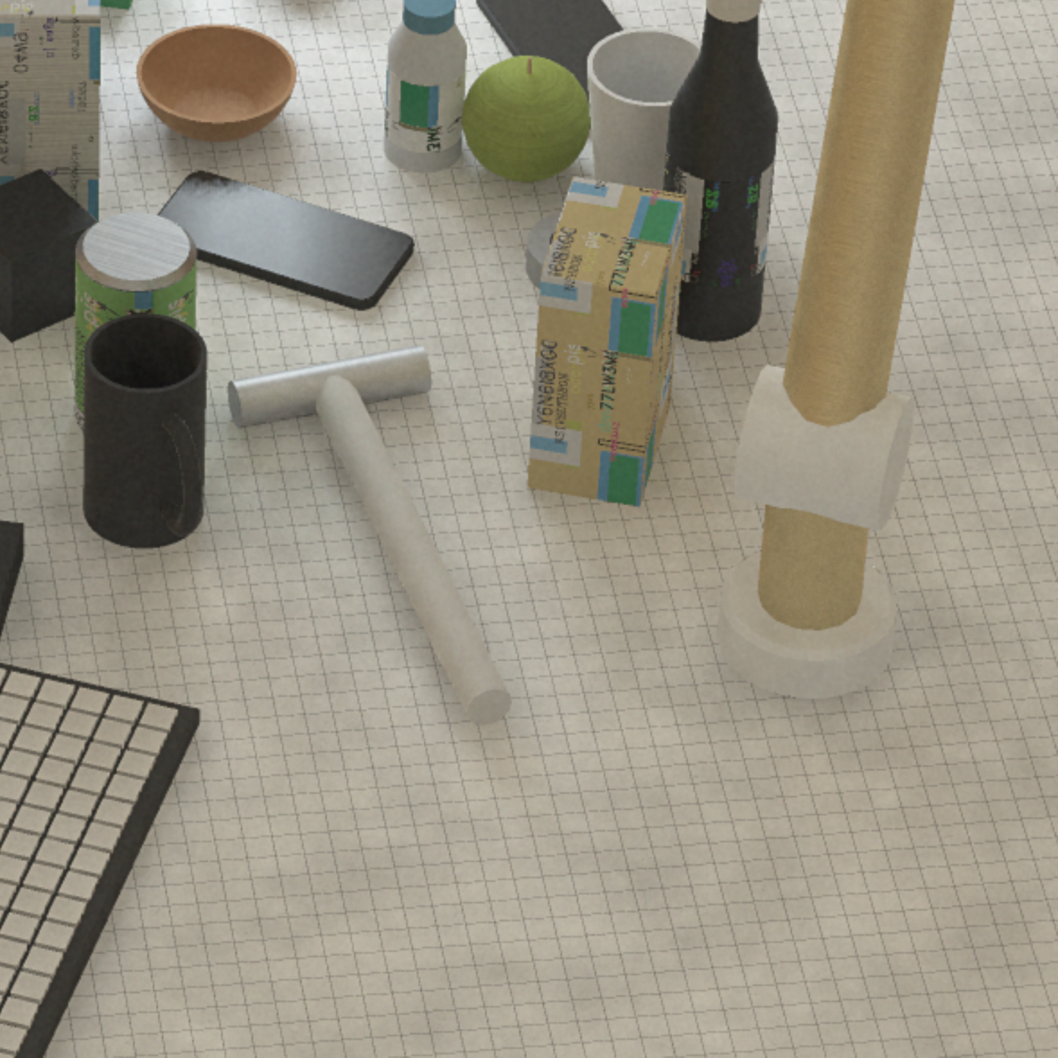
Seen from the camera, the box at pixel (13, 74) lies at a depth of 12.8 feet.
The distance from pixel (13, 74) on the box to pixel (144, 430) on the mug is 0.9 feet.
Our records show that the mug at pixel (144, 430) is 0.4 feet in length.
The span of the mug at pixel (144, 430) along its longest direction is 0.4 feet.
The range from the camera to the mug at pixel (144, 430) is 11.9 feet.
